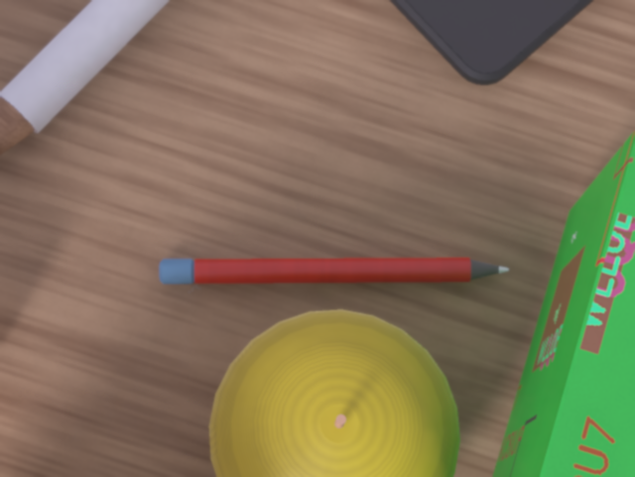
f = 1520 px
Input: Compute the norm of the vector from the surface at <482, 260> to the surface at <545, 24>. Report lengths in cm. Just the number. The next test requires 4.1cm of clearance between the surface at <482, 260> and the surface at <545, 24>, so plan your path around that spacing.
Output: 7.8
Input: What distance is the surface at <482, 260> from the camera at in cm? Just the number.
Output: 47.5
